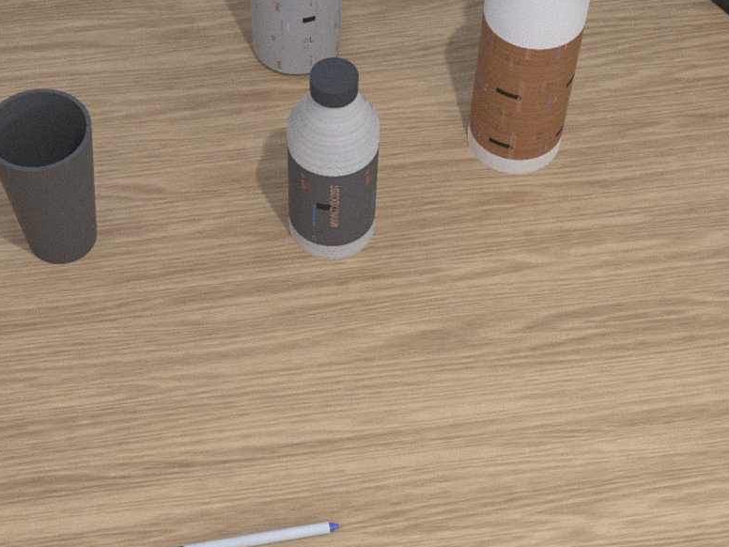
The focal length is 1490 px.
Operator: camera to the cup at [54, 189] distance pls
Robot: 93cm
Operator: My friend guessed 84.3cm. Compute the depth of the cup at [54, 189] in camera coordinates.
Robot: 93cm
